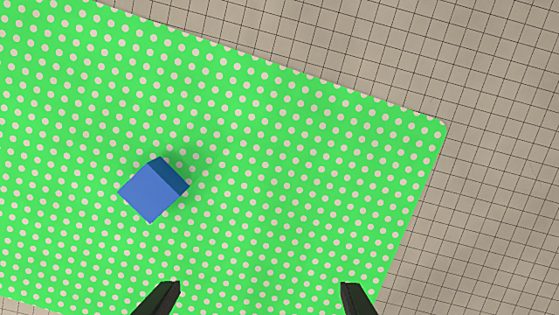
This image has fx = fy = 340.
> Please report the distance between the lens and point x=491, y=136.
315 millimetres
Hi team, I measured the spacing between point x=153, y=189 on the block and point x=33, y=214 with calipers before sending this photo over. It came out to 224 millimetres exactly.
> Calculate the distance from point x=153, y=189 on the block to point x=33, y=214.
224 millimetres
